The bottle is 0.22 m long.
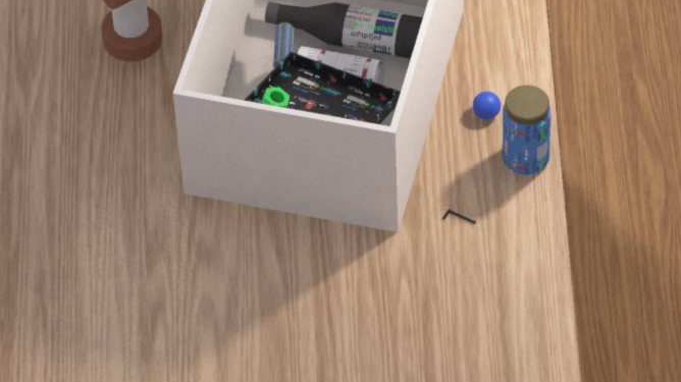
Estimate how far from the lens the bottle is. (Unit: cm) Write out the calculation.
Physical size = 22.0 cm (given)
Edges: (265, 11), (416, 38)
Size in pixels = sqrt((416 - 265)**2 + (38 - 11)**2) = 153 px
Focal length ~ 3420 px
Distance from the camera = focal length * physical size / size in pixels = 3420 * 22.0 / 153 = 491.8 cm
